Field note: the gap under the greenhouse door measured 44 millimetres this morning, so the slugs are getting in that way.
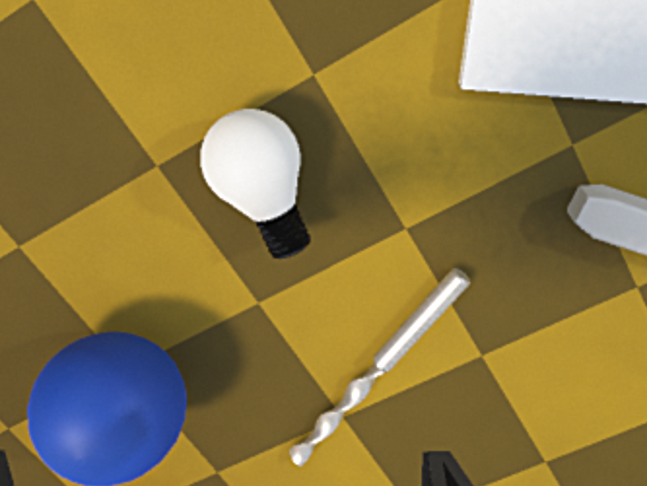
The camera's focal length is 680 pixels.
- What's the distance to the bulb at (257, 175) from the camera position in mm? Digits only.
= 160
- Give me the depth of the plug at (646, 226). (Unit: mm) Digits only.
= 172
